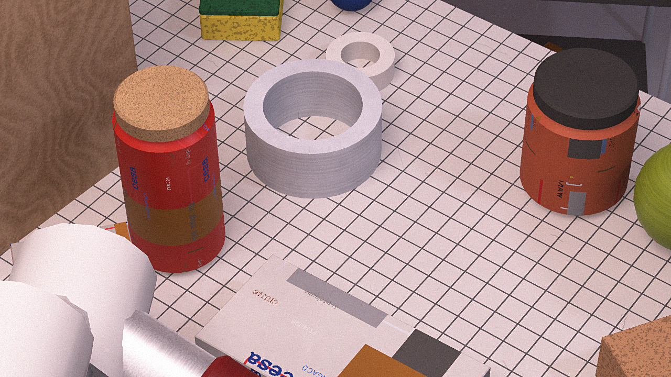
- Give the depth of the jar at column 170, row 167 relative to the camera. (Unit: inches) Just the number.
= 42
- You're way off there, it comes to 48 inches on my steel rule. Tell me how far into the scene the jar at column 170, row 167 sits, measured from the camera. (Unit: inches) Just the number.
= 48
